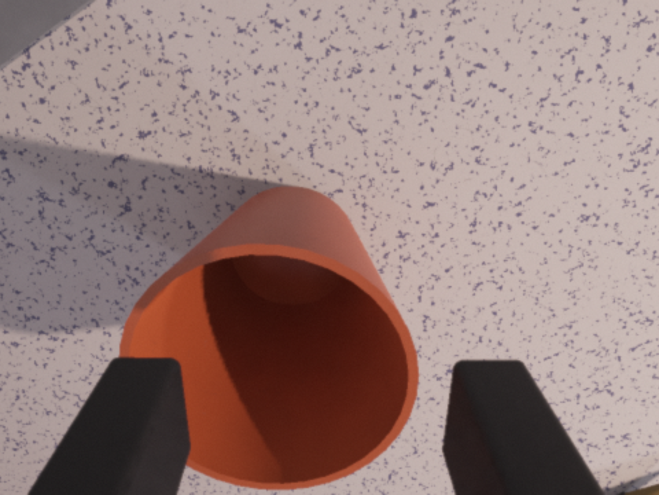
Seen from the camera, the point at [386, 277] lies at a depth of 24.2 centimetres.
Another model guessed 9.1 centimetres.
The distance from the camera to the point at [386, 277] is 24.2 centimetres.
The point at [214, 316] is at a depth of 20.7 centimetres.
